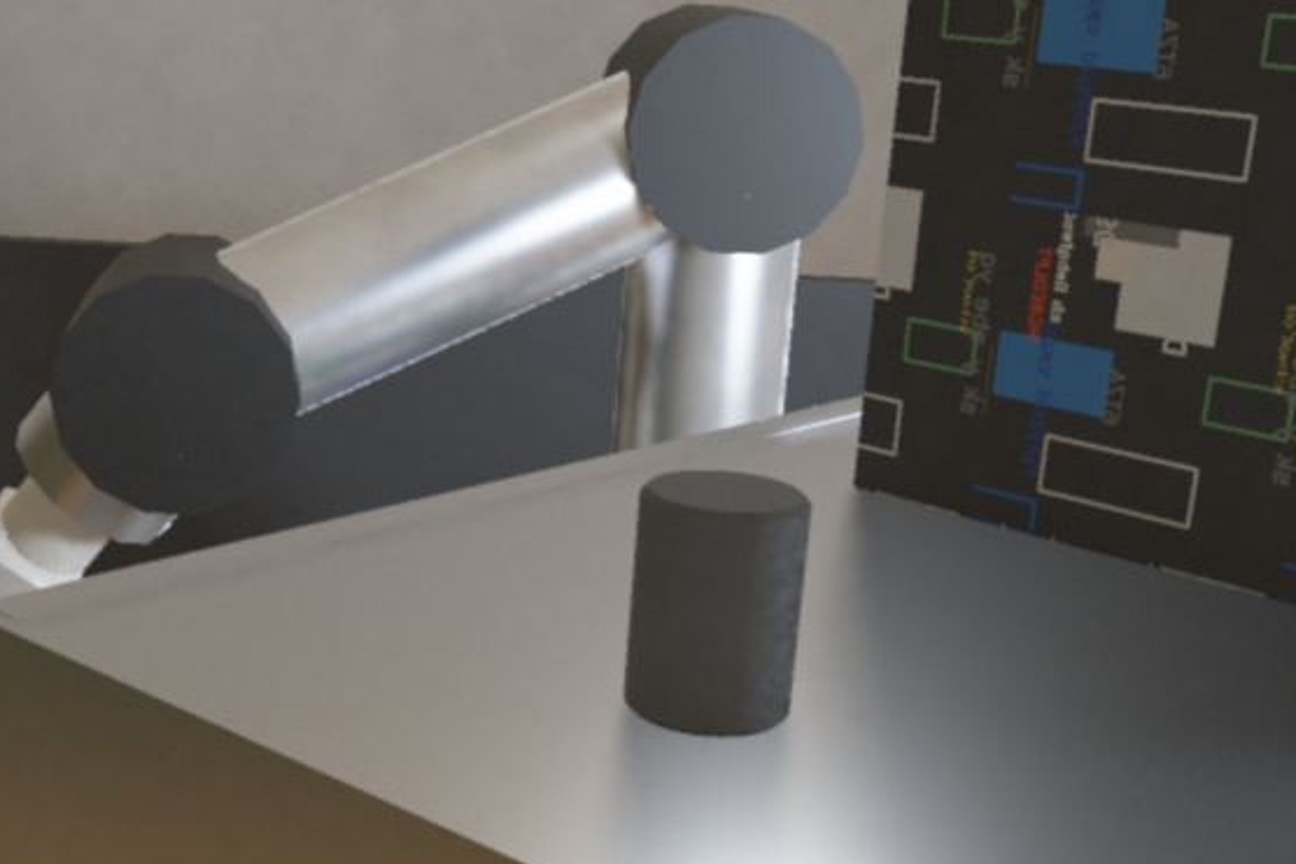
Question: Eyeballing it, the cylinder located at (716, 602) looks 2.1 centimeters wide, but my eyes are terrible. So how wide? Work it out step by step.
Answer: Depth ≈ 30.5 cm
Edge pixels: (632, 596), (799, 611)
Size in the image = √((799 - 632)² + (611 - 596)²) = 168 px
Focal length ≈ 2050 px
Physical size = depth × size in the image / focal length = 30.5 × 168 / 2050 = 2.5 cm
